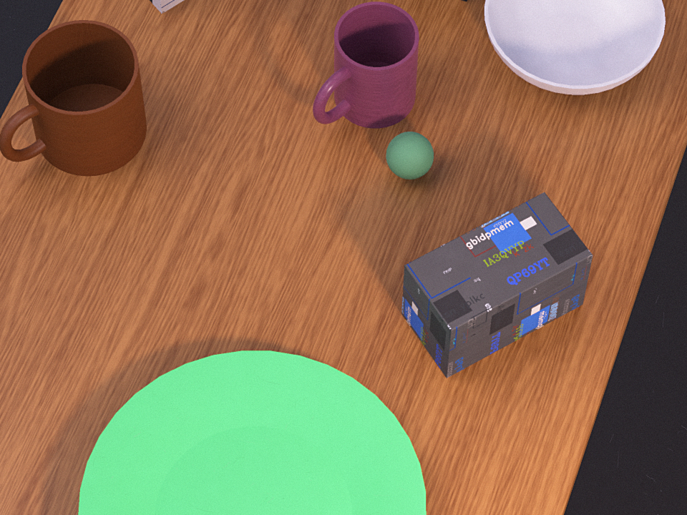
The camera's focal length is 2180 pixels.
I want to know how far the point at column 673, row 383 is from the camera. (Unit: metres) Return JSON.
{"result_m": 2.7}

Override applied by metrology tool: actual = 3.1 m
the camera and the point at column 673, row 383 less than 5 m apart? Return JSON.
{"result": true}

